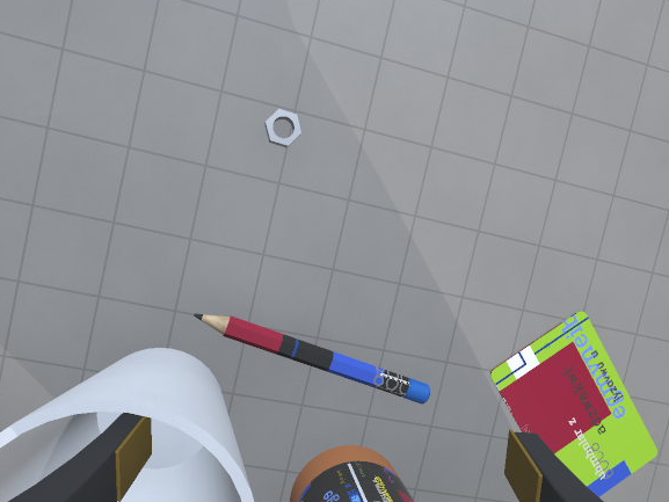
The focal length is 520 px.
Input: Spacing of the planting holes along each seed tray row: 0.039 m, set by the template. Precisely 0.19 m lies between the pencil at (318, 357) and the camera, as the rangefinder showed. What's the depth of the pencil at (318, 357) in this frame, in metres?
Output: 0.19 m
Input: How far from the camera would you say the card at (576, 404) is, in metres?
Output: around 0.219 m
